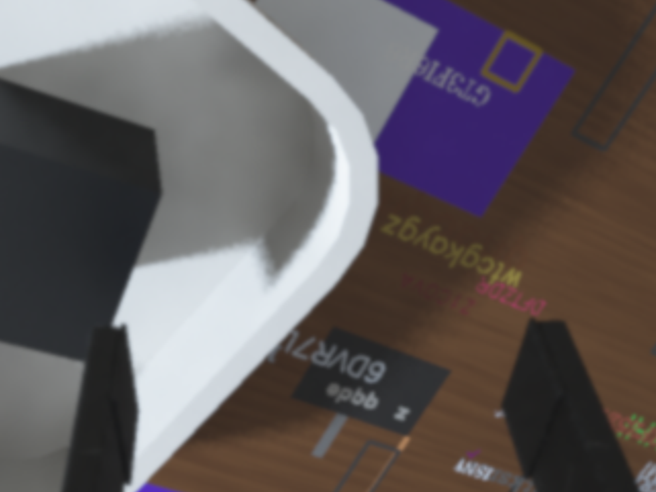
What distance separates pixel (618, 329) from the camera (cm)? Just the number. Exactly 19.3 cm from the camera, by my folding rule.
19.3
